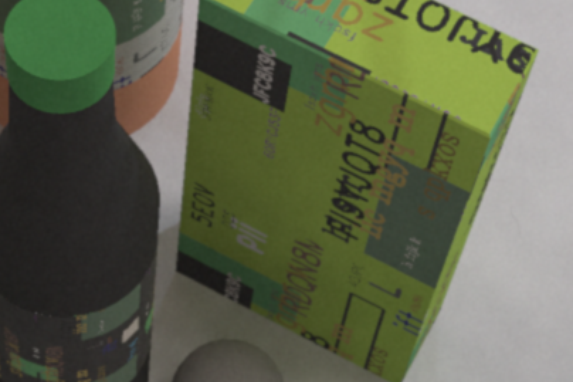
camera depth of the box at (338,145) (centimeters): 58
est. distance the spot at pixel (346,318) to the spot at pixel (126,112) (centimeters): 13
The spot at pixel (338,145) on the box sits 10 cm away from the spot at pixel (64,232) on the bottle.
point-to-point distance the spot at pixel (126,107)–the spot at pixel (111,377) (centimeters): 14
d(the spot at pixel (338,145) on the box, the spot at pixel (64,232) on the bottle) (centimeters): 10
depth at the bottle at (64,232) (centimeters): 57
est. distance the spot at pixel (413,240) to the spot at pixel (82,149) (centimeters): 14
